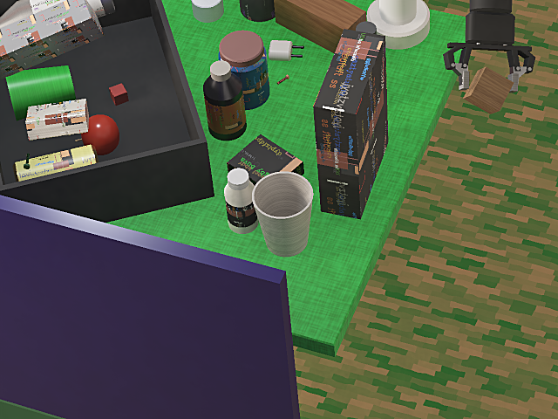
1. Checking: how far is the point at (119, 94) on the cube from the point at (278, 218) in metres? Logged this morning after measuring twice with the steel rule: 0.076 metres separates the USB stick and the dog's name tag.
0.4
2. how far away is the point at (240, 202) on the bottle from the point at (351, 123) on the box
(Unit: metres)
0.2
